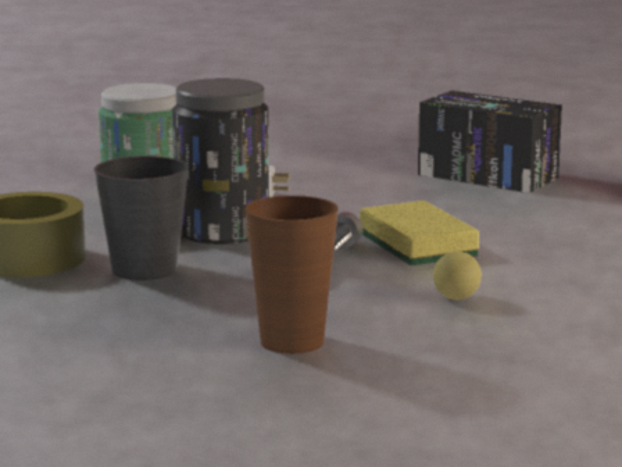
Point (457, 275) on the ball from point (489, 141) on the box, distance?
0.37 m.

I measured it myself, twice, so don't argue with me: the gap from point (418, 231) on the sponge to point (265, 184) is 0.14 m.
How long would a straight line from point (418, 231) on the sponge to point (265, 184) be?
0.14 m.

